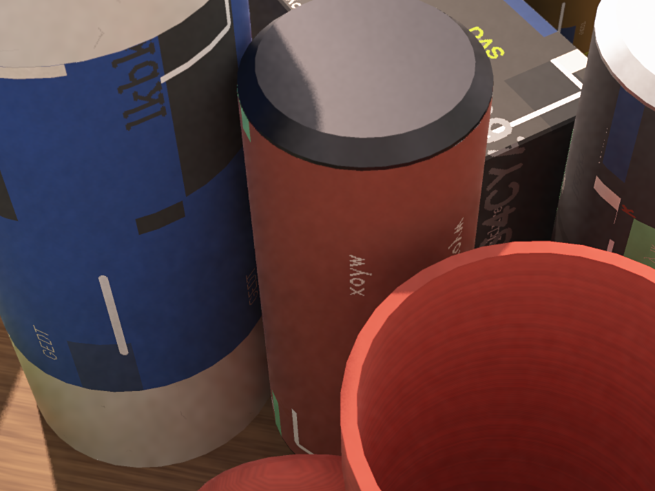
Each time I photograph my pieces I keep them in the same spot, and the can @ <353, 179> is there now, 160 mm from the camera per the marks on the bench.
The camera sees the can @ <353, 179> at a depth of 160 mm.
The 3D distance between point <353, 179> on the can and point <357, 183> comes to 1 mm.
